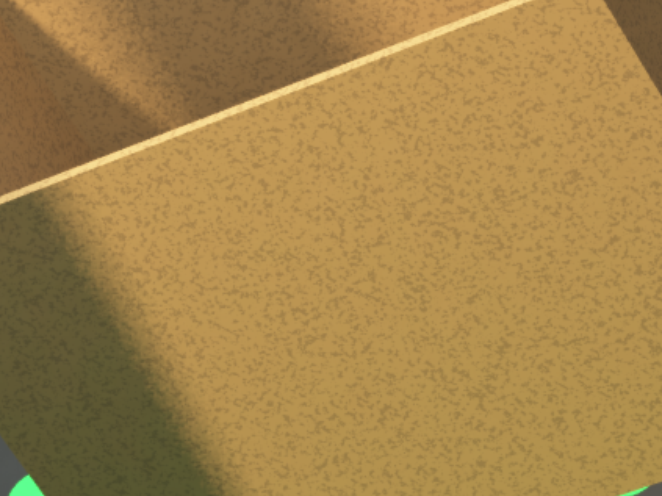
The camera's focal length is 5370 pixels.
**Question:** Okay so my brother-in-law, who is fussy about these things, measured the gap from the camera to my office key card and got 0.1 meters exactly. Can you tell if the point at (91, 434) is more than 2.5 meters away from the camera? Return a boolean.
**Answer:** False

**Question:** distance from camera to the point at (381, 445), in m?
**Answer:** 2

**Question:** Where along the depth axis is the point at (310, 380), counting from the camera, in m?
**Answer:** 2

